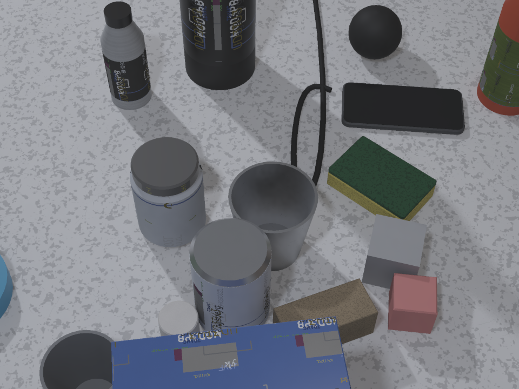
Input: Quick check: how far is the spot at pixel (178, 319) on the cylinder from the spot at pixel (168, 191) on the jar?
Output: ~122 millimeters
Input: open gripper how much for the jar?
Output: 69 millimeters
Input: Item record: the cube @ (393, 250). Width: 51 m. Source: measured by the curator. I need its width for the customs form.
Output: I think there's been a mix-up: it looks like 51 millimeters, not 51 m.
